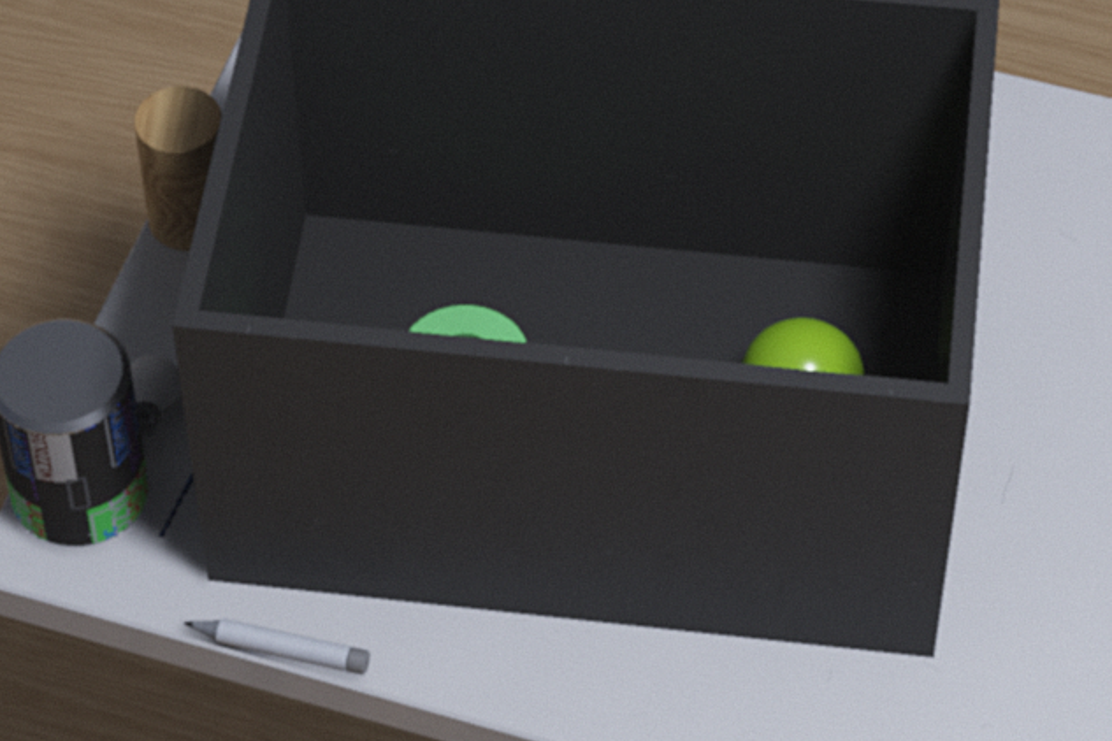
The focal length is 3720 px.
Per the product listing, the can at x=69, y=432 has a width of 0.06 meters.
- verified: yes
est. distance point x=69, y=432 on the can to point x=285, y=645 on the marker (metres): 0.13
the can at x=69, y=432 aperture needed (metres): 0.06
